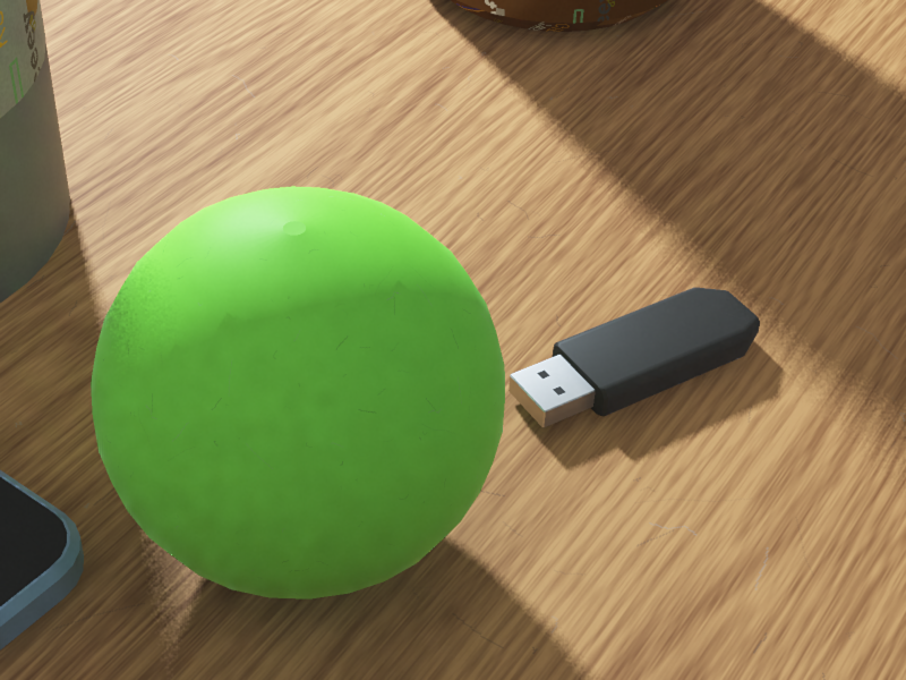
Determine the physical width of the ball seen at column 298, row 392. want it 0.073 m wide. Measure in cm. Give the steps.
Distance ≈ 24.5 cm
Endpoints: (92, 393), (504, 393)
Size in pixels = 504 − 92 = 412 px
Focal length ≈ 1570 px
Physical size = distance × size in pixels / focal length = 24.5 × 412 / 1570 = 6.4 cm
